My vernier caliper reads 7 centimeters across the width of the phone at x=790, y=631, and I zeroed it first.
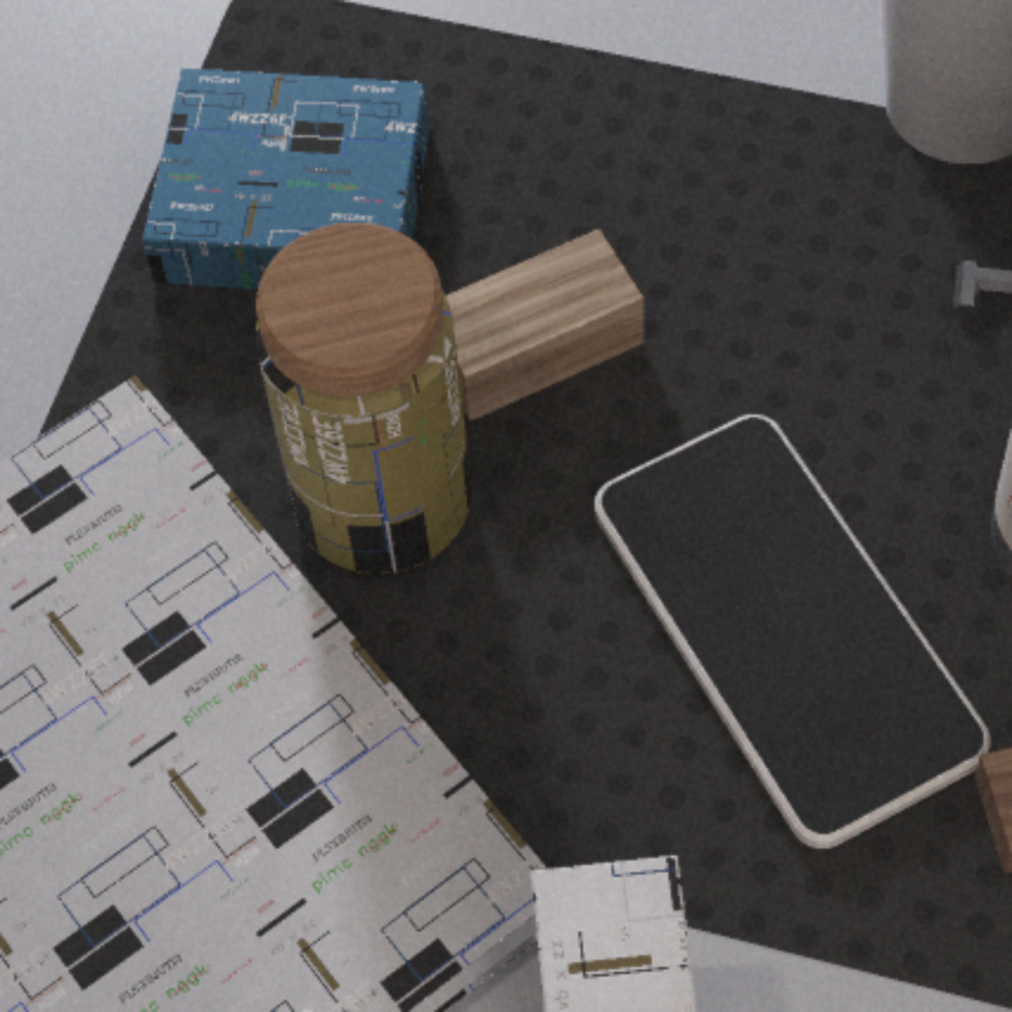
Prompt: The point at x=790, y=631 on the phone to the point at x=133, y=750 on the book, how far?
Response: 21 centimeters

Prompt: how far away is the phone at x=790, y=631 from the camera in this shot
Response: 83.3 centimeters

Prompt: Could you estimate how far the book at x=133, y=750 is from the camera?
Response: 80.1 centimeters

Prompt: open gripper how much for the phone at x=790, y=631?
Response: 7 centimeters

